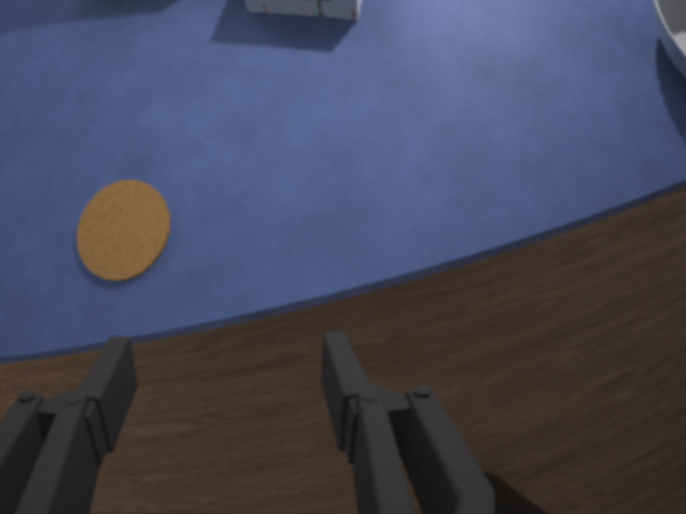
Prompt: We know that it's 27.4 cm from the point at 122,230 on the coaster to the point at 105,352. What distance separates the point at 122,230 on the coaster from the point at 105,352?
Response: 27.4 cm

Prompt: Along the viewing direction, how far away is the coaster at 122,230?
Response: Approx. 38.8 cm

